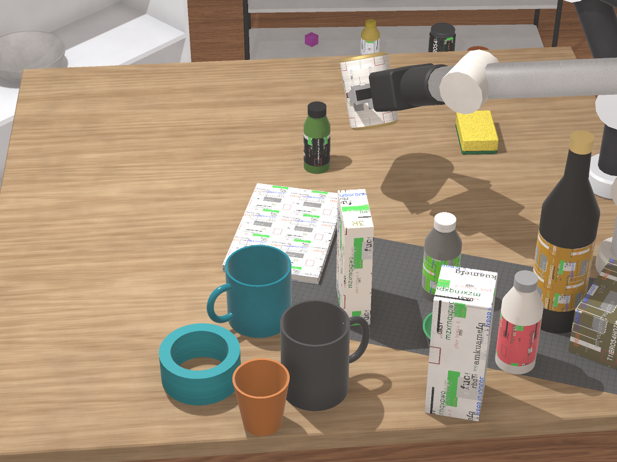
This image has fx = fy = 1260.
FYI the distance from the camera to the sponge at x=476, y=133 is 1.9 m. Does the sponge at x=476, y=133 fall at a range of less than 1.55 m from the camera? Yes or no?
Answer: no
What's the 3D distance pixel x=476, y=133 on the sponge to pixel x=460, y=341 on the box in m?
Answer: around 0.58 m
